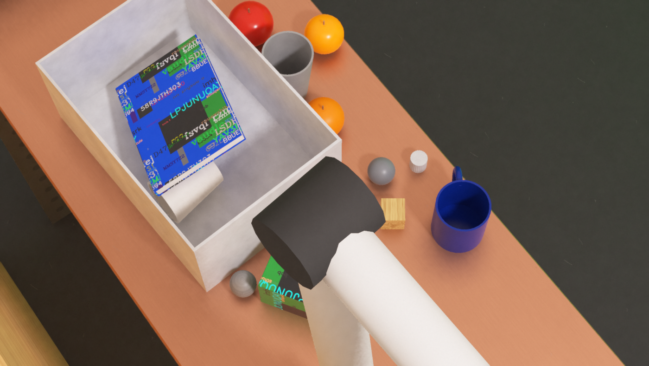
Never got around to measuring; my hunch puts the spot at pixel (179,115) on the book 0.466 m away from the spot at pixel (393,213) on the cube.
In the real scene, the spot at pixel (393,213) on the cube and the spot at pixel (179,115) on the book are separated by 0.351 m, point to point.
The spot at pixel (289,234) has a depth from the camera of 0.912 m.
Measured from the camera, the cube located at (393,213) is 1.722 m away.
